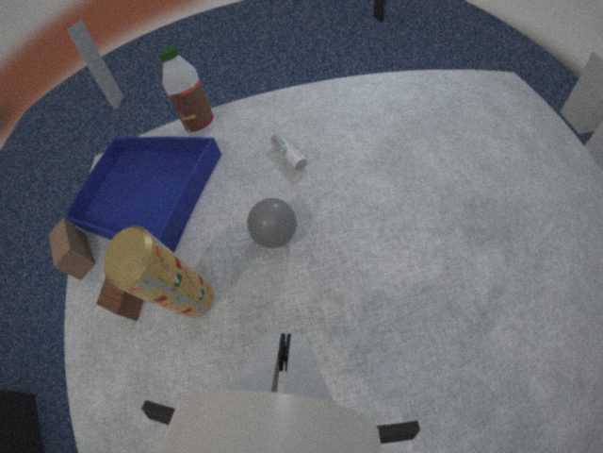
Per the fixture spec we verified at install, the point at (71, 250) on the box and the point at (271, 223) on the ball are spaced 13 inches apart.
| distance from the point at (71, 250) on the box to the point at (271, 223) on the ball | 13 inches |
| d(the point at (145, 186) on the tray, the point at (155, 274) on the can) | 12 inches |
